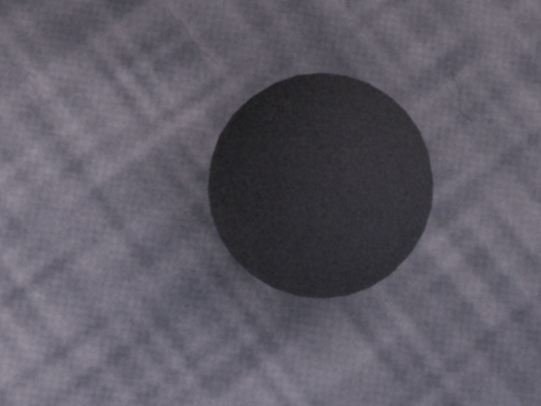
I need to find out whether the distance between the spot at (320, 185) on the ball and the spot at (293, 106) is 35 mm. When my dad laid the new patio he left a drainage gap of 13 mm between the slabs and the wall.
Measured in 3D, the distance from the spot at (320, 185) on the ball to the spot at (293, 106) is 16 mm.
